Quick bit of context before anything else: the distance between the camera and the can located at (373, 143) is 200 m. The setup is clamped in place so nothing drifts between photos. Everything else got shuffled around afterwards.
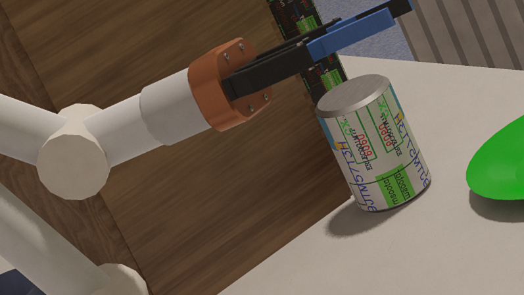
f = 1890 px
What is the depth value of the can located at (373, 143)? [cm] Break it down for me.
200 m can't be right, so I'll go by the picture.
True size ≈ 7.2 cm
Opposite edges: (337, 160), (409, 127)
Apparent size = √((409 - 337)² + (160 - 127)²) = 79 px
Depth = focal length · true size / apparent size = 1890 · 7.2 / 79 = 172.3 cm
